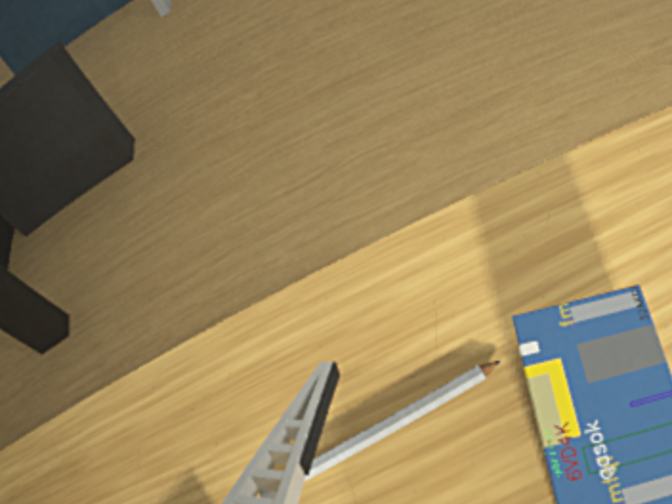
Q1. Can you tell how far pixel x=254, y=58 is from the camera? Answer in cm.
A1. 172.9 cm

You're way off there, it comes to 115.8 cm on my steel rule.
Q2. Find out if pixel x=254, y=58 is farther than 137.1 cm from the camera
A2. No

